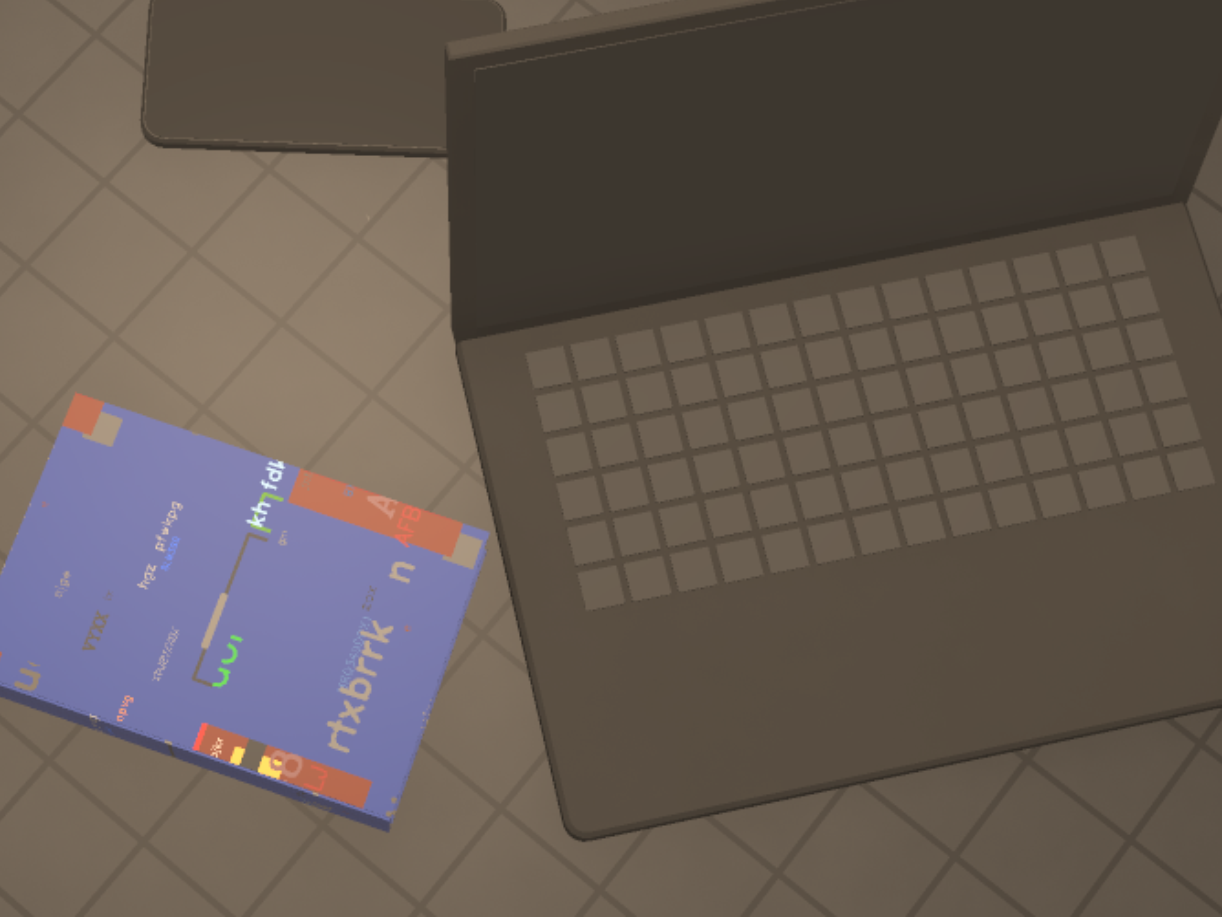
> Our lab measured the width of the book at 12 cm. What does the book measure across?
12 cm
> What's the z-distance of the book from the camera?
100.8 cm
